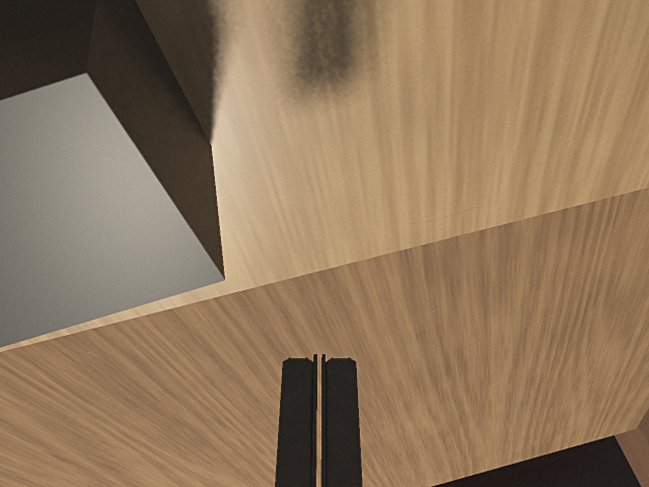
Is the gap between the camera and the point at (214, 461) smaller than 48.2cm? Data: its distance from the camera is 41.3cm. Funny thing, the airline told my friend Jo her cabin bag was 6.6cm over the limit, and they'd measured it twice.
Yes.
